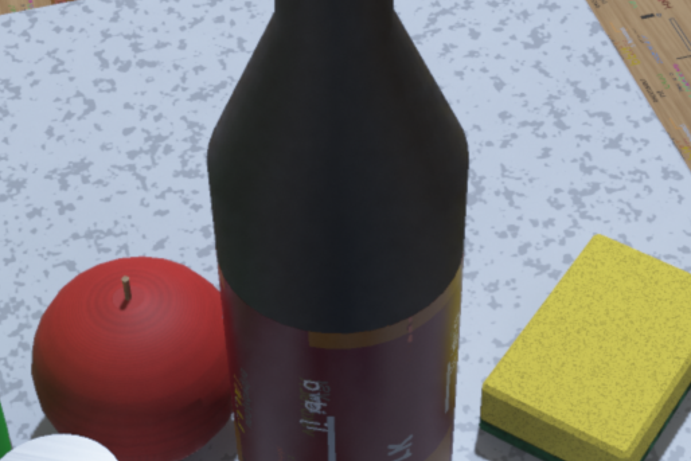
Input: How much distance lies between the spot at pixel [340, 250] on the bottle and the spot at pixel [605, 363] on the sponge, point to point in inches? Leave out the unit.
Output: 8
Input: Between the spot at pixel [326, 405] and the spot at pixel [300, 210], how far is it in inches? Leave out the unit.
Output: 3
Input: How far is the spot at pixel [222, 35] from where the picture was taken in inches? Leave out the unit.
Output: 32
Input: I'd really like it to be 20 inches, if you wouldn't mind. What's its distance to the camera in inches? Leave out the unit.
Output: 32
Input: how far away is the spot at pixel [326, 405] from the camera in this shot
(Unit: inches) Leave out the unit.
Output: 20
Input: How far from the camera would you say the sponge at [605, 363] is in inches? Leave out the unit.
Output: 25
